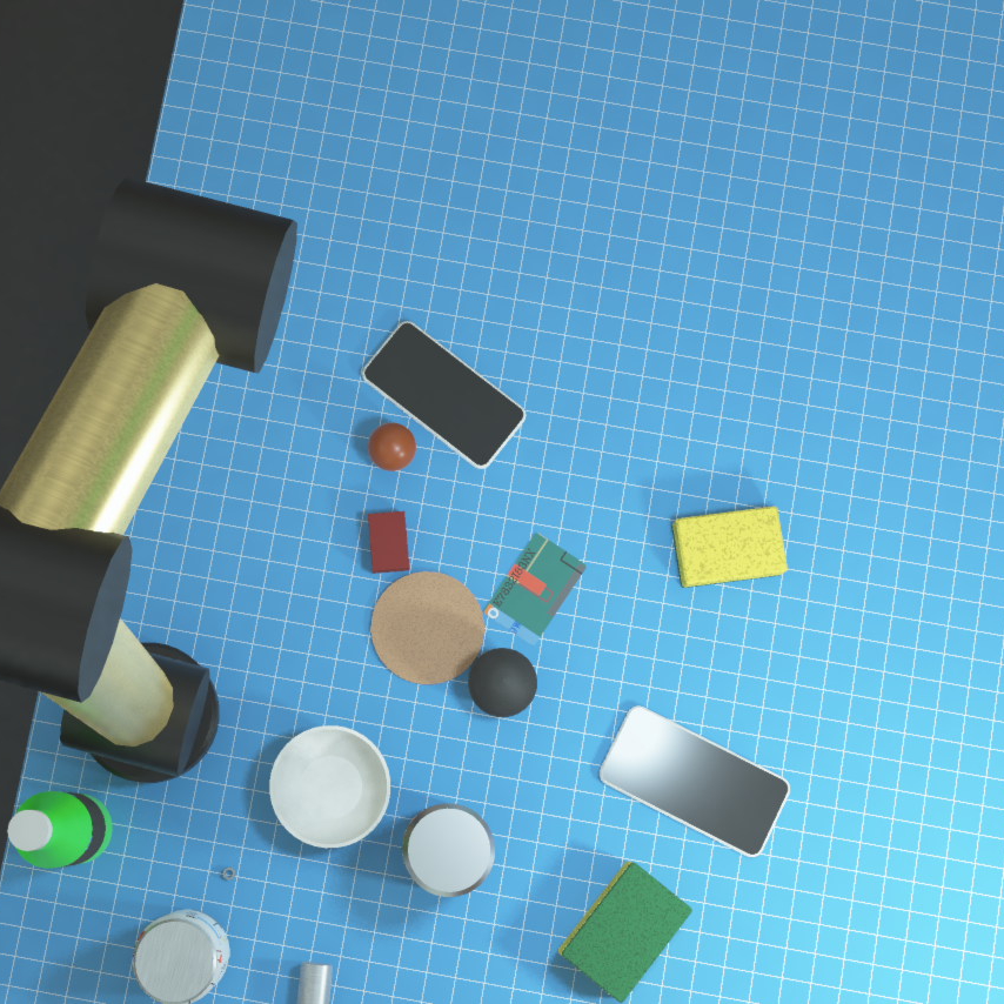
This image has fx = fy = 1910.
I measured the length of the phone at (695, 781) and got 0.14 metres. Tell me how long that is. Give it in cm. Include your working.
True size = 14.0 cm, as given
Answer: 14.0 cm
